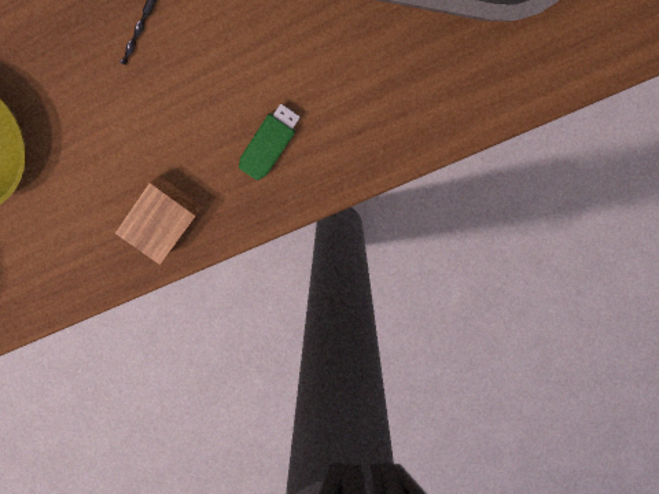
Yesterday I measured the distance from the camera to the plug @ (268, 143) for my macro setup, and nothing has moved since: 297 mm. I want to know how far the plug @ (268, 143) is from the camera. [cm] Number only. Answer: 29.7
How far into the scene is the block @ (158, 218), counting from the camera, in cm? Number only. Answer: 30.1
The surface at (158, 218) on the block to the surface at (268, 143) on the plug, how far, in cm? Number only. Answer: 6.9
